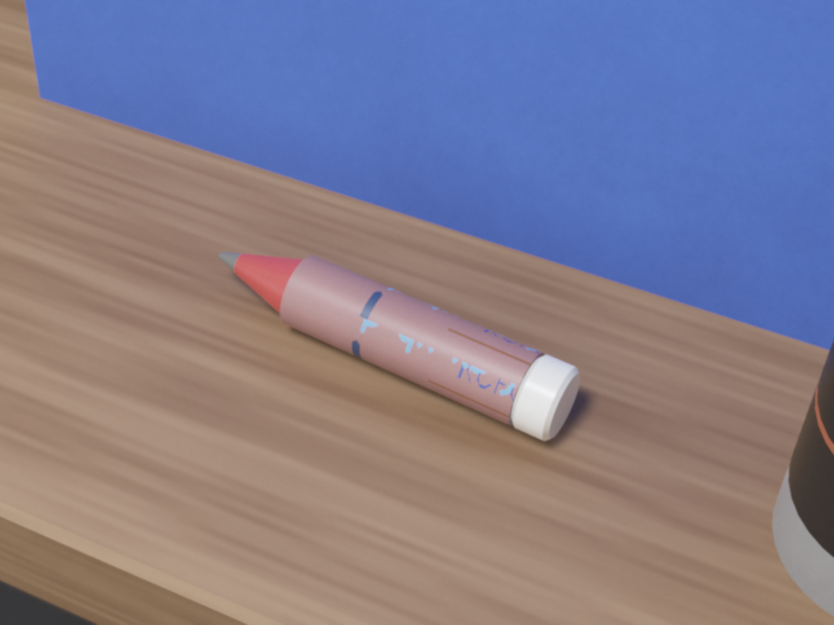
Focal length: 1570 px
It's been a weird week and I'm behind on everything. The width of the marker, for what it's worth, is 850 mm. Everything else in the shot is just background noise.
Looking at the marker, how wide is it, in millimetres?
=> Roughly 16 mm. The 850 mm figure must have the wrong number or unit.
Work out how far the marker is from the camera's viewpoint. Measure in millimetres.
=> 329 mm
